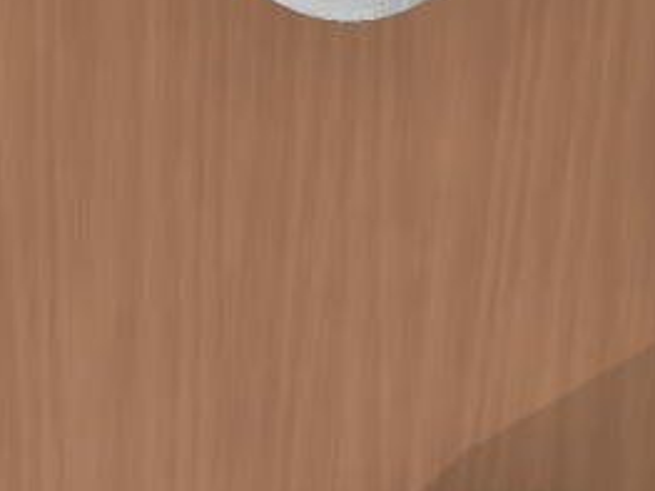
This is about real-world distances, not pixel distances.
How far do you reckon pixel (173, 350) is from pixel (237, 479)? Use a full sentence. In the real scene, pixel (173, 350) and pixel (237, 479) are separated by 3.9 centimetres, point to point.
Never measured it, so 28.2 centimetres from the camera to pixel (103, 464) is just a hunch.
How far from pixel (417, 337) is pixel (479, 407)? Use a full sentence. In the real scene, pixel (479, 407) and pixel (417, 337) are separated by 2.5 centimetres, point to point.
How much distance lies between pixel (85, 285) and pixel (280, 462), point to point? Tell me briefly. The Euclidean distance from pixel (85, 285) to pixel (280, 462) measures 6.9 centimetres.
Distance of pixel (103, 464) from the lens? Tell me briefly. The z-distance from the camera to pixel (103, 464) is 29.1 centimetres.
